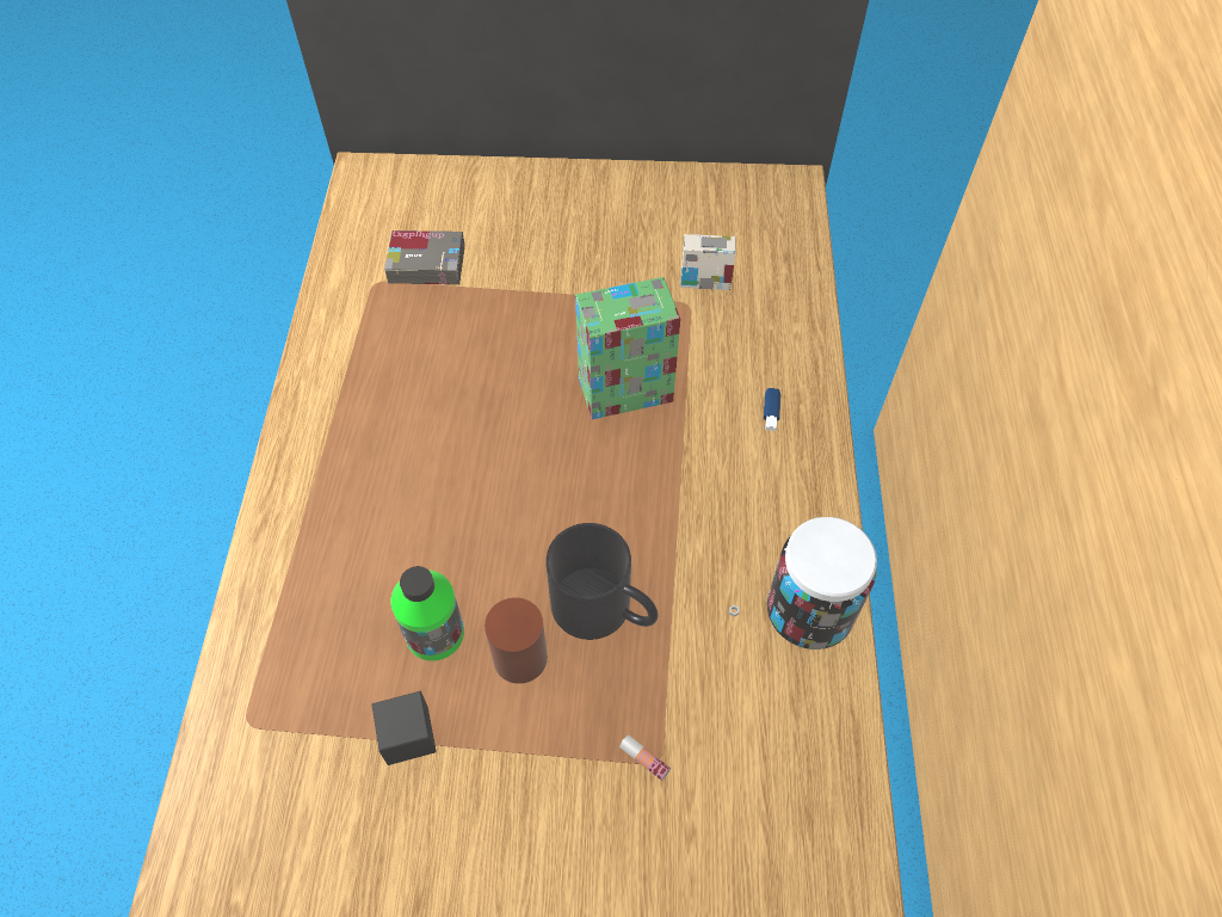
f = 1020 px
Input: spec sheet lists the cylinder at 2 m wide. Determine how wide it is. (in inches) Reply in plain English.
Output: 2 m can't be right. It looks like about 2 inches.
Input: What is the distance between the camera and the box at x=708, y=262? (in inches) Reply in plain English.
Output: That's 48.8 inches.
